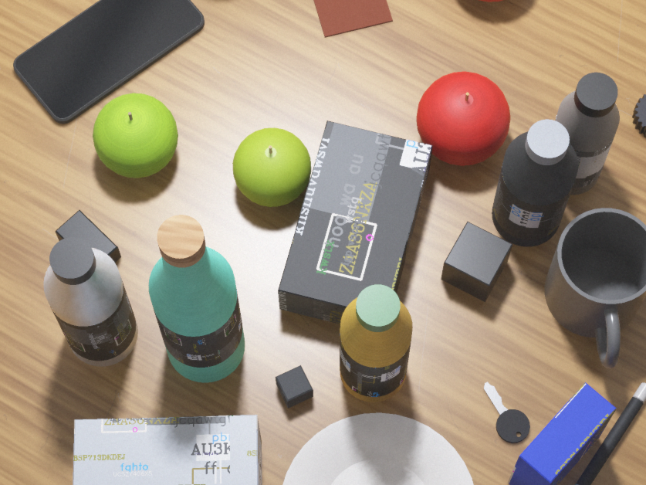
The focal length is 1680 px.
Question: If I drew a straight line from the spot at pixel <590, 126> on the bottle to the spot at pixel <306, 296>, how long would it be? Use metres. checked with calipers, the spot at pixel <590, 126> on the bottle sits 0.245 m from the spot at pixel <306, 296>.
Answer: 0.245

